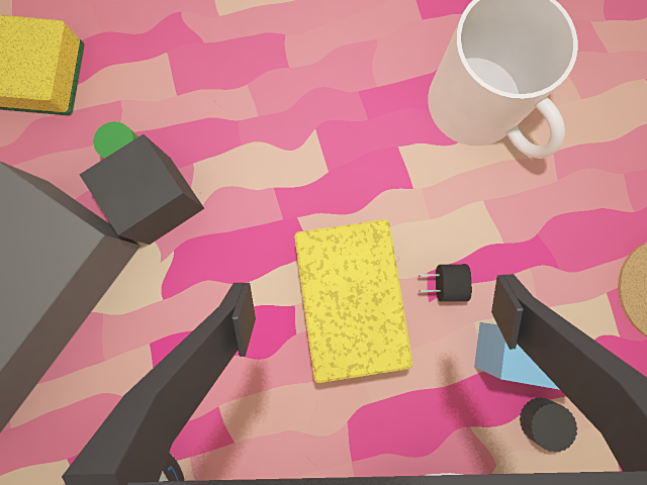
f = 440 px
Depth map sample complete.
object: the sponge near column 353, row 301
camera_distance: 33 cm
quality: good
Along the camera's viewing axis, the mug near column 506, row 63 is 38.1 cm out.
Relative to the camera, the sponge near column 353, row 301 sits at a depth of 33 cm.
